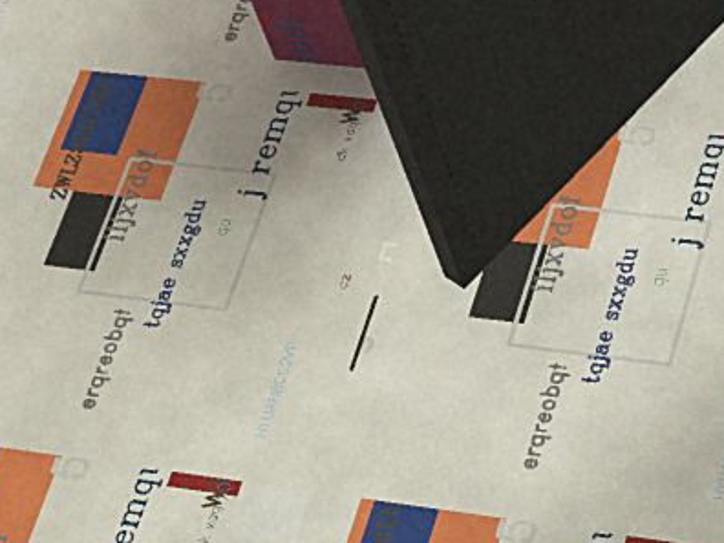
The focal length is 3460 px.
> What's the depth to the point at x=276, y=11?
1190 millimeters
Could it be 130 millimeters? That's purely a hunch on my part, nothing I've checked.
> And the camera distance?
1190 millimeters
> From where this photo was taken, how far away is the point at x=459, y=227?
984 millimeters
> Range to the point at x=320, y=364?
1138 millimeters
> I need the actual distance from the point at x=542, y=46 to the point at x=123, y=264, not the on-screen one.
257 millimeters
